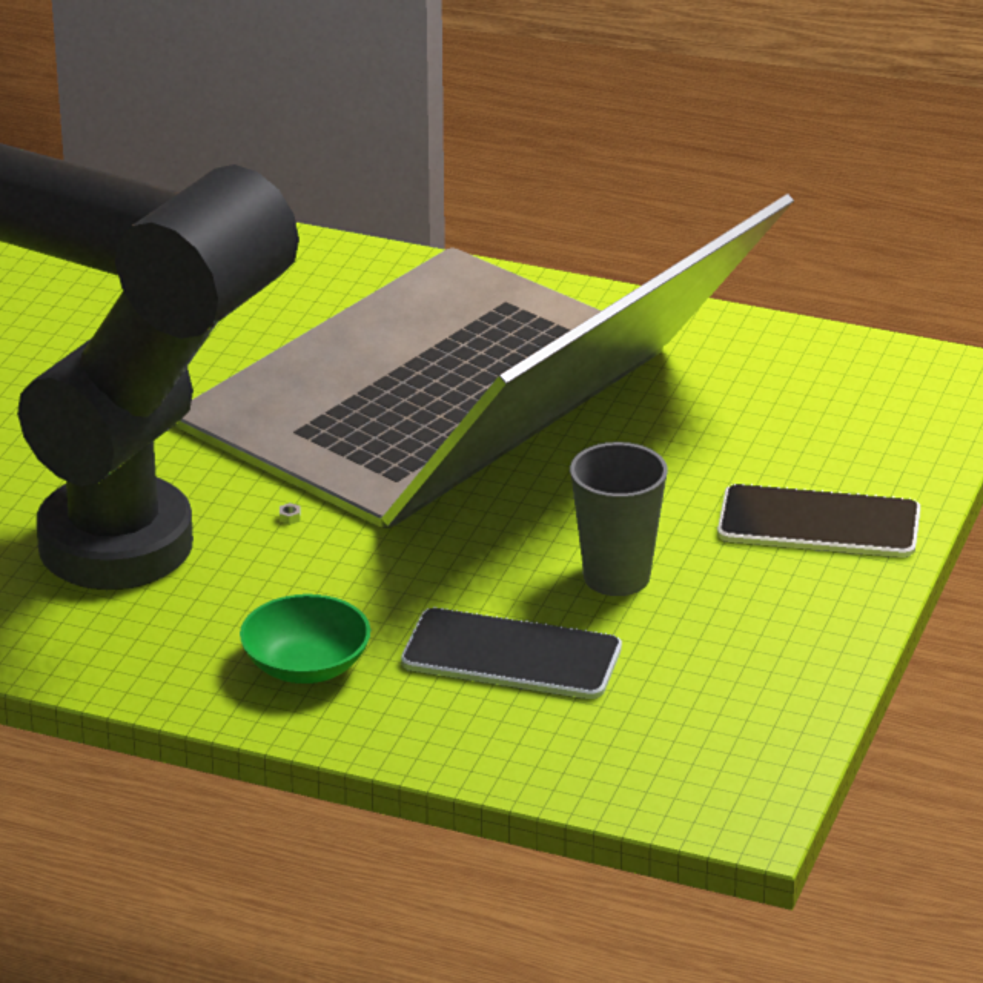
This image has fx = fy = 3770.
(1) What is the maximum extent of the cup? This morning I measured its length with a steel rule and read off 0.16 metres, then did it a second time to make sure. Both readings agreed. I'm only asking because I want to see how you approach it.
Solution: 0.16 metres.
